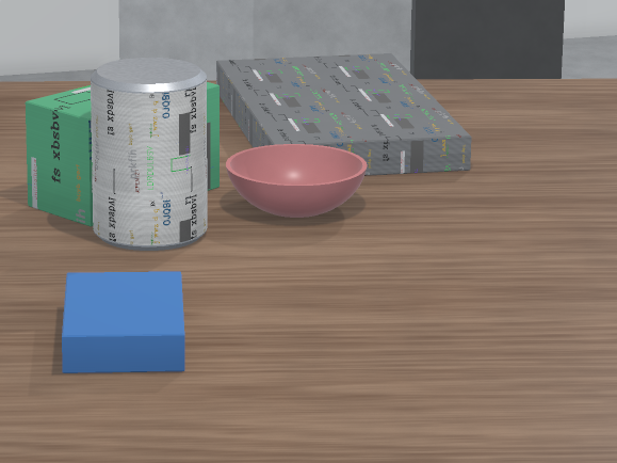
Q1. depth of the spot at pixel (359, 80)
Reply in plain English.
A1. I'd estimate 6 feet.

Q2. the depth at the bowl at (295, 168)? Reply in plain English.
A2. I'd say 5.4 feet.

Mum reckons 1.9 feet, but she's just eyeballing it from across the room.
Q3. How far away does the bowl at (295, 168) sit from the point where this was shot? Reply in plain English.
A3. It's roughly 5.4 feet from the lens.

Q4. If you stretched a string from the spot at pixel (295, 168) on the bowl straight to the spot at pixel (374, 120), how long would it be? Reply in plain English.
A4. Somewhere around 0.3 feet.

